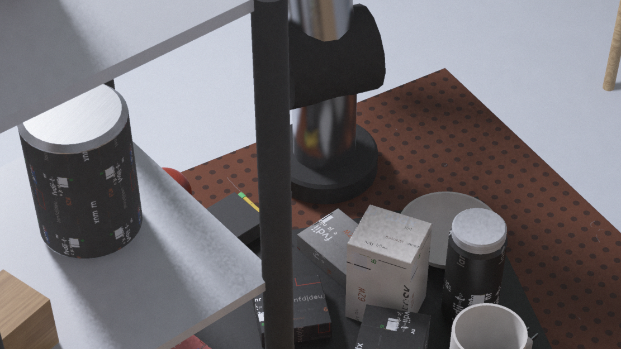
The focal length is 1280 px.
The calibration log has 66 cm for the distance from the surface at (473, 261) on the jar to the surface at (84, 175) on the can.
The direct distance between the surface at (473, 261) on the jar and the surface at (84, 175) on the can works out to 66 cm.
